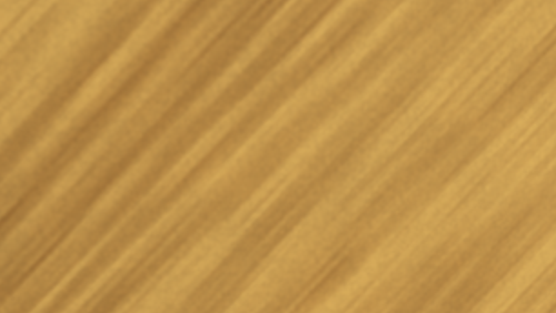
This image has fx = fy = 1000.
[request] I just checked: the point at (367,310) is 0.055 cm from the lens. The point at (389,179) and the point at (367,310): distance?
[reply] 1.8 cm
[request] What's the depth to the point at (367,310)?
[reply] 0.055 cm can't be right. It looks like about 13 cm.
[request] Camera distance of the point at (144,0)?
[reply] 11.5 cm
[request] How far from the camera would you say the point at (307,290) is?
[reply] 12.7 cm
